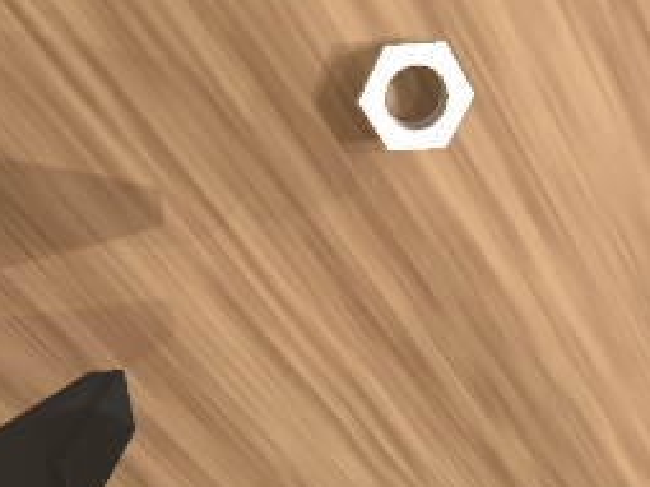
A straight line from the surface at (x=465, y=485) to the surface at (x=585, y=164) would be 15.4 centimeters long.
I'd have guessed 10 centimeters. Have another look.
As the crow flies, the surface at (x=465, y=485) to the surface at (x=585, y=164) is 15.4 centimeters.
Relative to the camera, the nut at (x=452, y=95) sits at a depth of 19.3 centimeters.
